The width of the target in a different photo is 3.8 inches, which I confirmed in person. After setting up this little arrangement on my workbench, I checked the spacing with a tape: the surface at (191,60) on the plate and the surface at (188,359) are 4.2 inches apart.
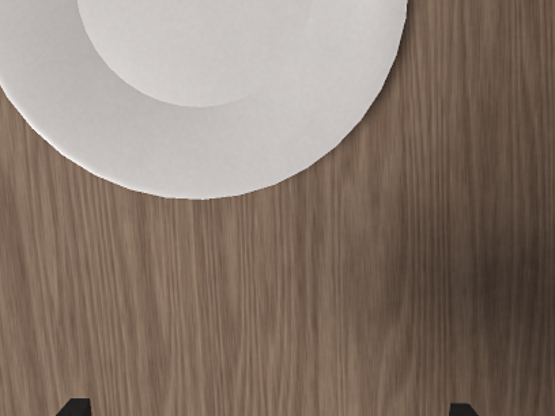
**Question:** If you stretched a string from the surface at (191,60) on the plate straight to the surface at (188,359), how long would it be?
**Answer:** 4.2 inches

